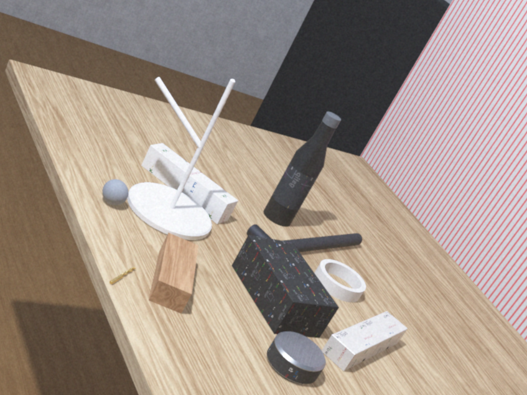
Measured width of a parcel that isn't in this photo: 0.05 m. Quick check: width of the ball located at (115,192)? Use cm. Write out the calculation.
Depth ≈ 137.2 cm
Edges: (102, 192), (128, 192)
Size in the image = 128 − 102 = 26 px
Focal length ≈ 840 px
True size = depth × size in the image ÷ focal length = 137.2 × 26 ÷ 840 = 4.2 cm
